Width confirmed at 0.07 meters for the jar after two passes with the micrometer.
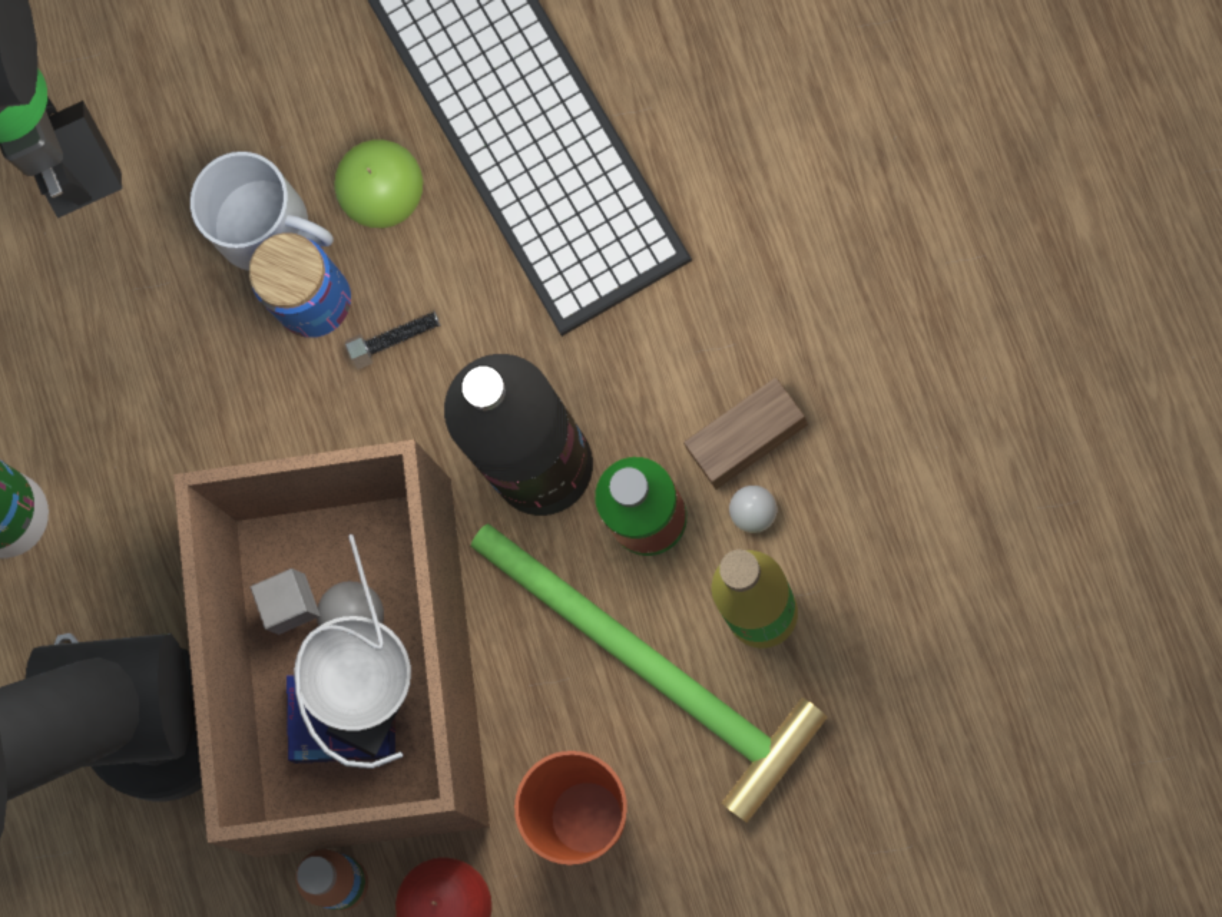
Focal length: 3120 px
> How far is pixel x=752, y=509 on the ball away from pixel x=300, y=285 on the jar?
~0.45 meters
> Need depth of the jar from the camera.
~2.81 meters
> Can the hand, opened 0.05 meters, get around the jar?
no
